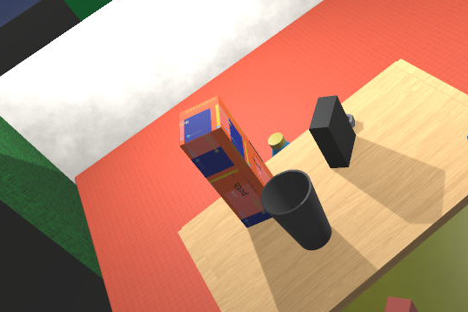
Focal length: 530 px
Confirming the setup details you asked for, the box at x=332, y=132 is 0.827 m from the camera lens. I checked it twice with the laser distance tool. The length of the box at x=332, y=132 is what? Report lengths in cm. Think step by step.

Depth = 82.7 cm (given)
Endpoints: (317, 102), (348, 164)
Size in the image = sqrt((348 - 317)^2 + (164 - 102)^2) = 69 px
True size = depth * size in the image / focal length = 82.7 * 69 / 530 = 10.8 cm
